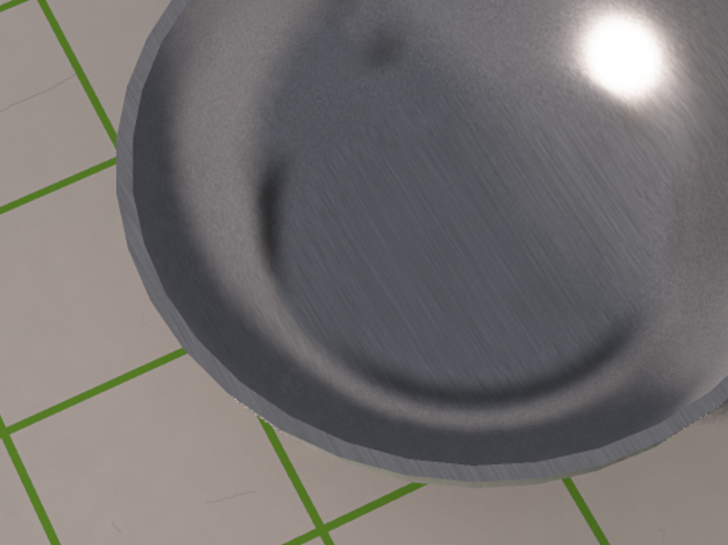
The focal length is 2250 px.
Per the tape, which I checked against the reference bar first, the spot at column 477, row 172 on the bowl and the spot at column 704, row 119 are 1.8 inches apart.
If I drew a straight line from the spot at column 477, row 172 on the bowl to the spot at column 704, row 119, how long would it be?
Straight line: 1.8 inches.

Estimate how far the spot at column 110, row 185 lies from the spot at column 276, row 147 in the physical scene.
Straight line: 1.4 inches.

